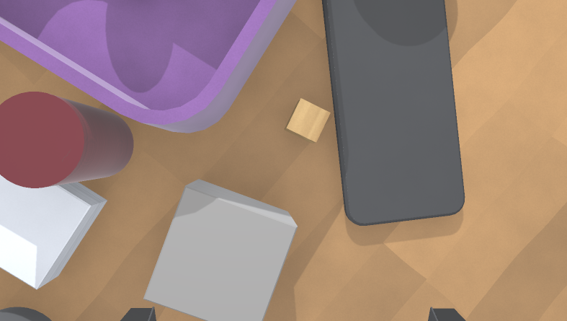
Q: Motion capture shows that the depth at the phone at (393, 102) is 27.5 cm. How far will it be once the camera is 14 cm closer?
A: 13.5 cm
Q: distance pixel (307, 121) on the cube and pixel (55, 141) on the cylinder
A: 13.3 cm
